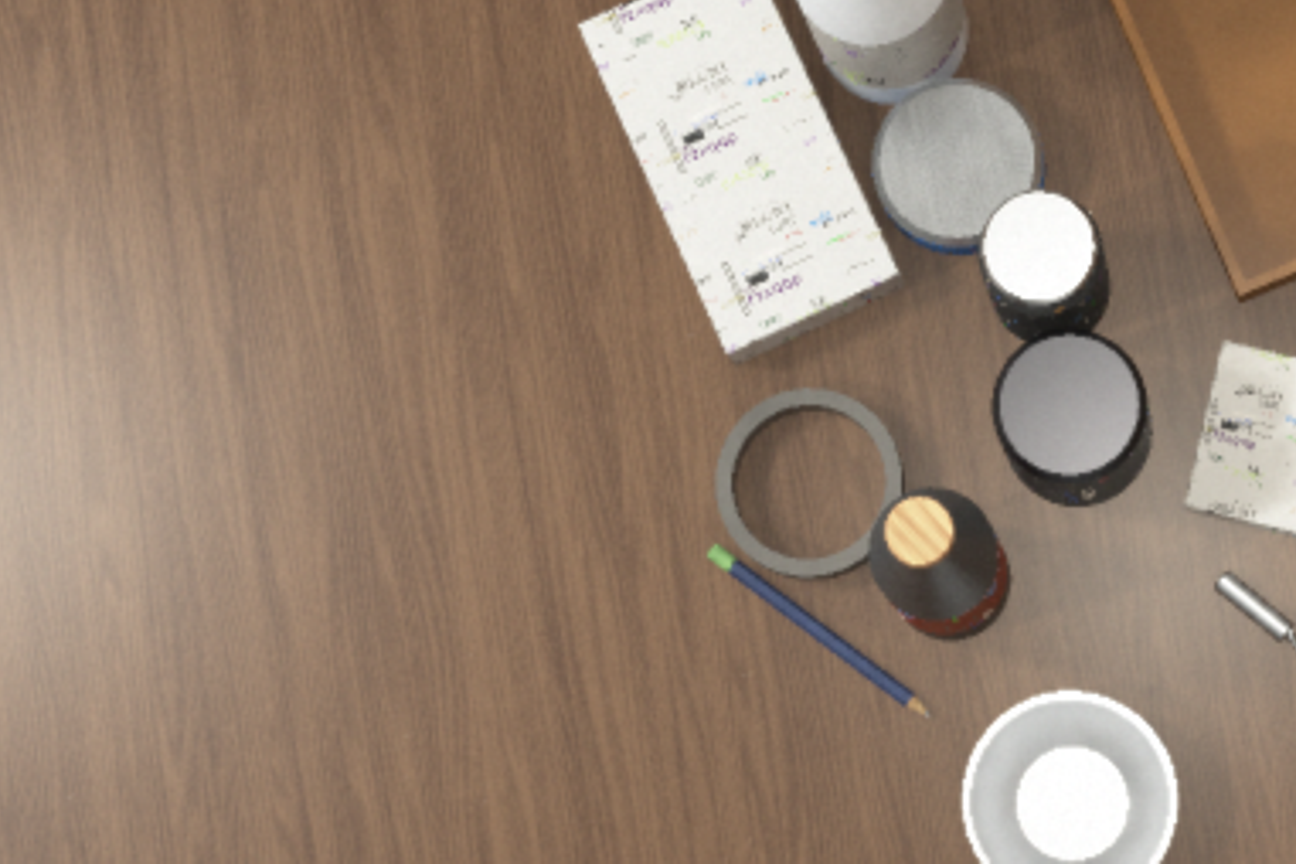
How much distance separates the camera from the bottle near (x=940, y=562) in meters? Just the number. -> 2.26
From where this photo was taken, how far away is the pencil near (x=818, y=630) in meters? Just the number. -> 2.45
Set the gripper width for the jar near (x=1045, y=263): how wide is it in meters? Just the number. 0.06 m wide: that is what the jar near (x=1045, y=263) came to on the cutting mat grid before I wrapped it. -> 0.06
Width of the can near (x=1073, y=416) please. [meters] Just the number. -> 0.08
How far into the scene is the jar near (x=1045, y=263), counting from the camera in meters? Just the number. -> 2.52
